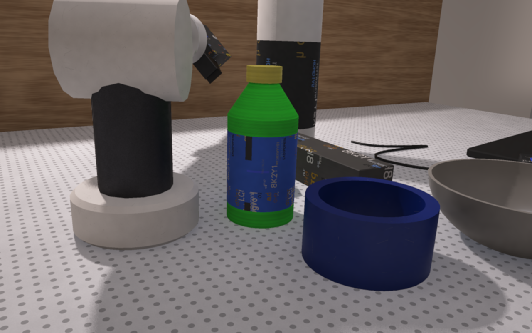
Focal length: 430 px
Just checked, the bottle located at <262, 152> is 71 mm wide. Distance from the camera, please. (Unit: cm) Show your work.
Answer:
True span ≈ 7.1 cm, as given
Opposite edges: (227, 145), (296, 147)
Span in pixels = sqrt((296 - 227)^2 + (147 - 145)^2) = 69 px
Distance from the camera = focal length * true span / span in pixels = 430 * 7.1 / 69 = 44.2 cm
